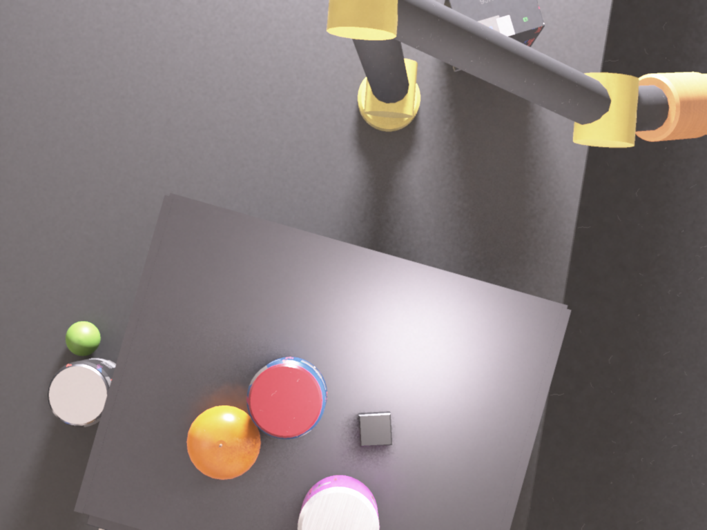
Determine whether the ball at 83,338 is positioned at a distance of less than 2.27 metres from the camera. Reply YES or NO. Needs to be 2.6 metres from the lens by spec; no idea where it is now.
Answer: YES.
